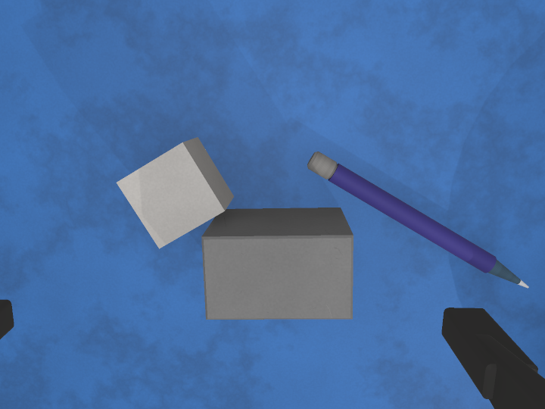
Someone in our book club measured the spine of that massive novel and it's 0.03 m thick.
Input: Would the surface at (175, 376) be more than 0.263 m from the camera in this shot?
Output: no
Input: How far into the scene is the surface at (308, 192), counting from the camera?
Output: 0.195 m
